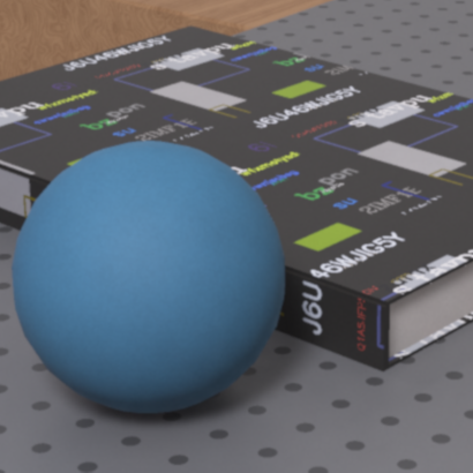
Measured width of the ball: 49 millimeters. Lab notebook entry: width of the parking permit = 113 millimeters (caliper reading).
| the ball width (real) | 49 millimeters |
